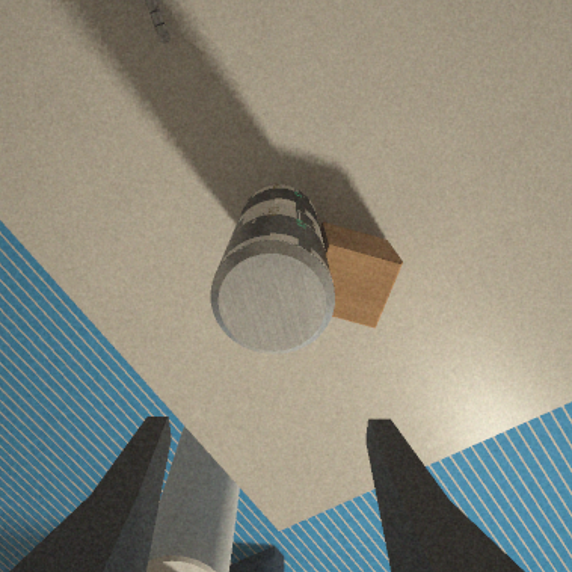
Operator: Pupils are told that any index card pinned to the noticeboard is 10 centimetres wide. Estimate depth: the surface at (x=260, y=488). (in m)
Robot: around 0.404 meters
